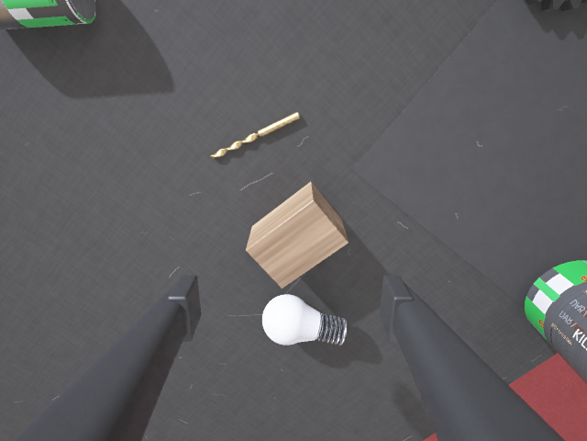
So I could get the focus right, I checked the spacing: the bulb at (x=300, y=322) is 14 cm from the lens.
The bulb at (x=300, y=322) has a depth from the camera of 14 cm.
